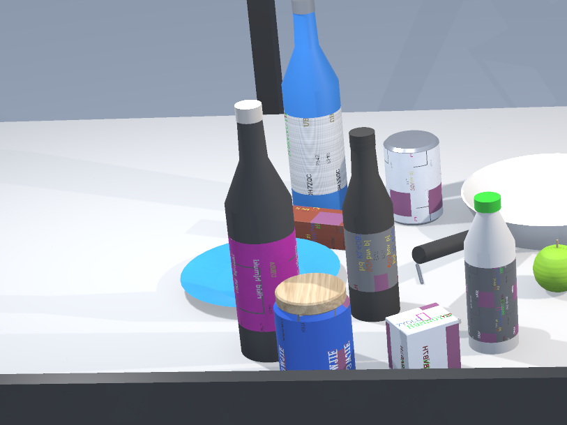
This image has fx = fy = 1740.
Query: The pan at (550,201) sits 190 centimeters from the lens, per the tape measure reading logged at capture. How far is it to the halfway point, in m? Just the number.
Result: 0.95
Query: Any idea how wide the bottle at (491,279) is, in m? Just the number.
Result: 0.05
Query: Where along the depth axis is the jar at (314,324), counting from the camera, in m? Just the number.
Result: 1.51
